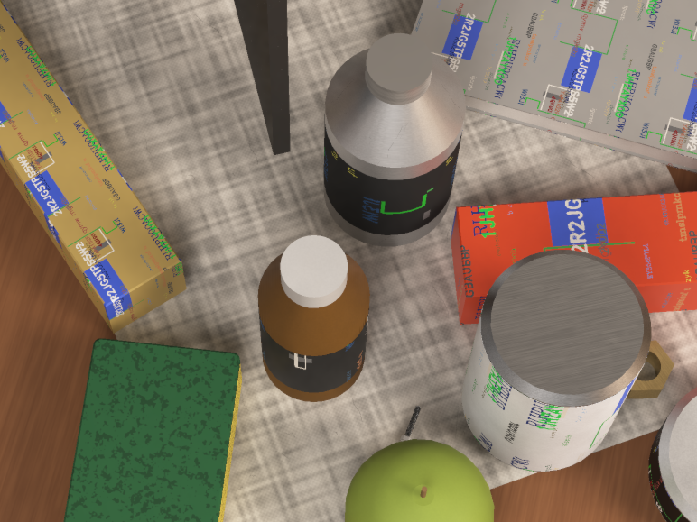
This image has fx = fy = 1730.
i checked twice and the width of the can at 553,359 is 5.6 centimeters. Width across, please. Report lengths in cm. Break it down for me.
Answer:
True size = 5.6 cm (from the question)
There's nothing to calculate: the width is 5.6 cm.
